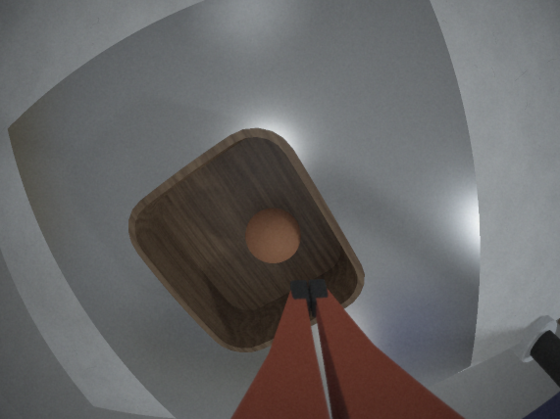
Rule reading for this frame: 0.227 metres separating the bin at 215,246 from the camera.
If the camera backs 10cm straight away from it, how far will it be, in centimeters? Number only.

32.7

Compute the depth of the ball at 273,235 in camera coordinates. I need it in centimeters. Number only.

18.3

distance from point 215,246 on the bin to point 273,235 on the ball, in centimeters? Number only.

6.8

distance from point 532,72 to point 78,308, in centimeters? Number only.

58

